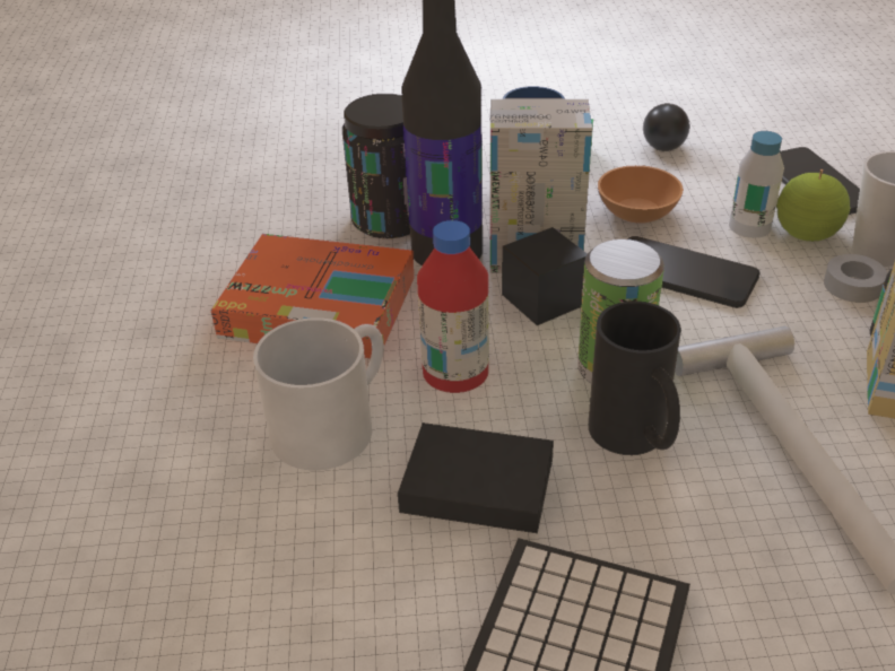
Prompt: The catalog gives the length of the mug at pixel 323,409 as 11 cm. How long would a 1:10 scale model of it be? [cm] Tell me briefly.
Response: That comes to 1.1 centimetres.

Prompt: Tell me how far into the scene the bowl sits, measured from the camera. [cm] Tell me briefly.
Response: The range from the camera to the bowl is 101.1 centimetres.

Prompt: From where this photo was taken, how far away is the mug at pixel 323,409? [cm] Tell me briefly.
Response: The camera sees the mug at pixel 323,409 at a depth of 69.8 centimetres.

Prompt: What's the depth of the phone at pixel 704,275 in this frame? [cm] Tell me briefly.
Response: The z-distance from the camera to the phone at pixel 704,275 is 90.2 centimetres.

